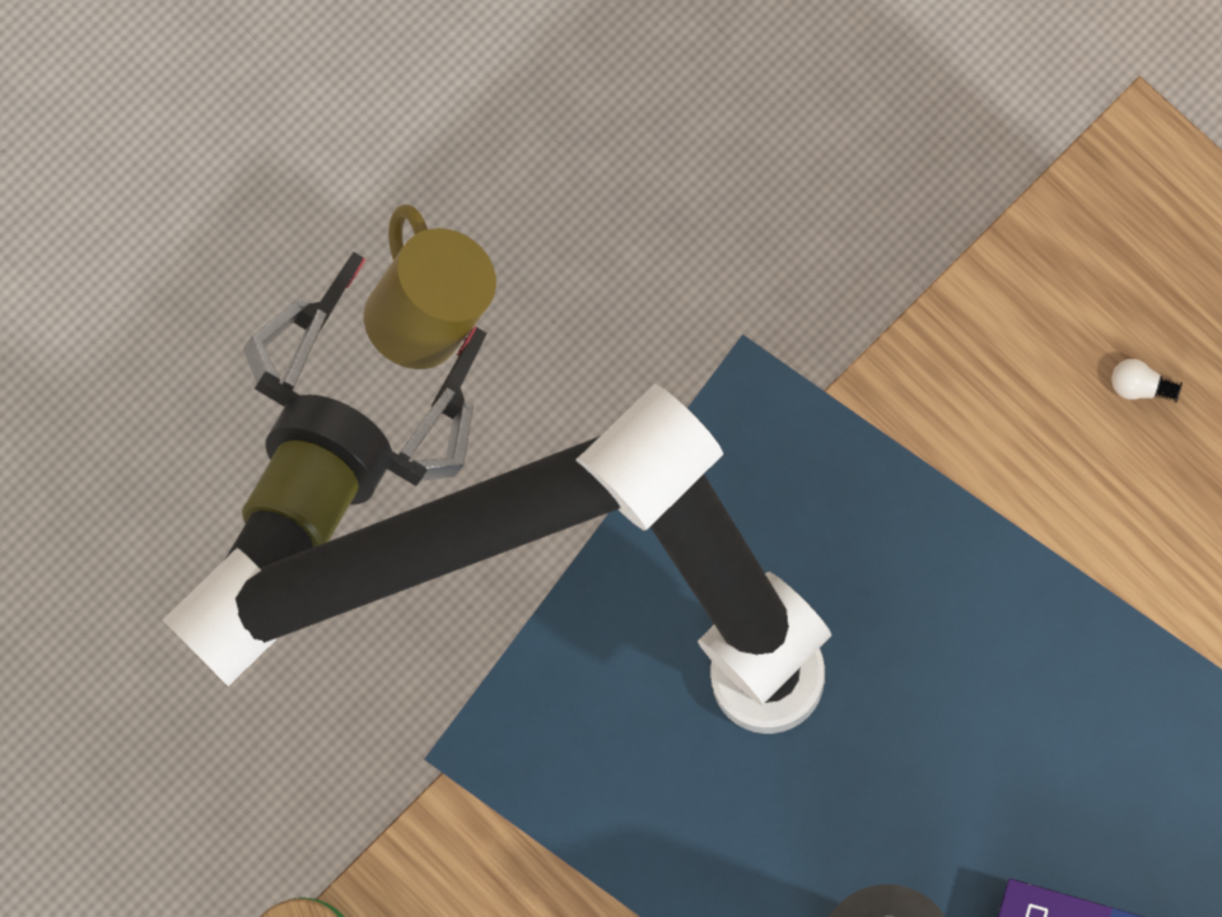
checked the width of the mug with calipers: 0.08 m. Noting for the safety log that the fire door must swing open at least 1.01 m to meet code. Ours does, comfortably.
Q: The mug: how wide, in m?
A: 0.08
